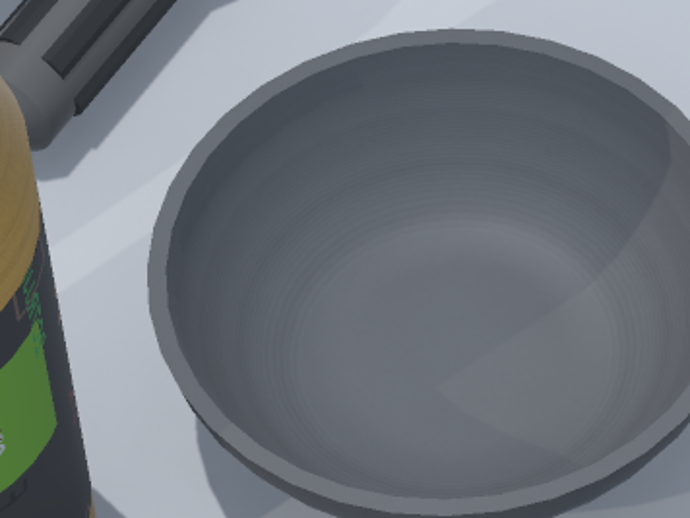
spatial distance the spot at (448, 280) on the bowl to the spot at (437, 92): 0.031 m.
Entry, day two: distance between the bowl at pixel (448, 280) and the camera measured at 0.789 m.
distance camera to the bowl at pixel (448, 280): 0.789 m.
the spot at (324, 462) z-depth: 0.766 m.
